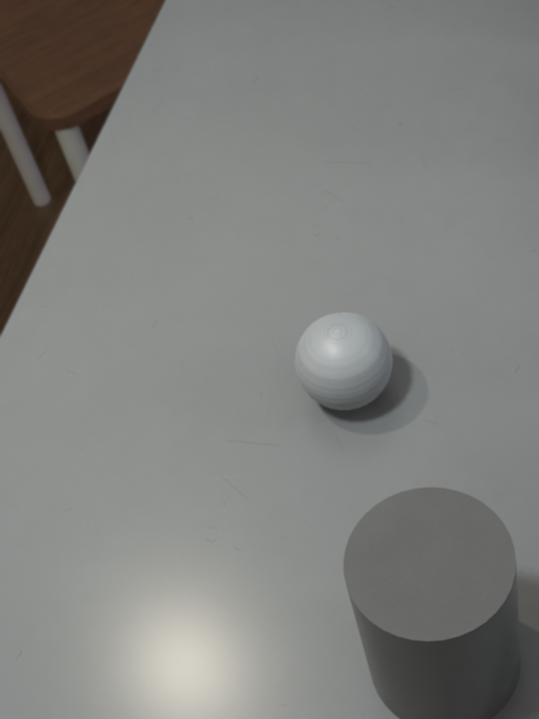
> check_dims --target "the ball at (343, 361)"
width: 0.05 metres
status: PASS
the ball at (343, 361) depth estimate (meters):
0.656
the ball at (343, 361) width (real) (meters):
0.05
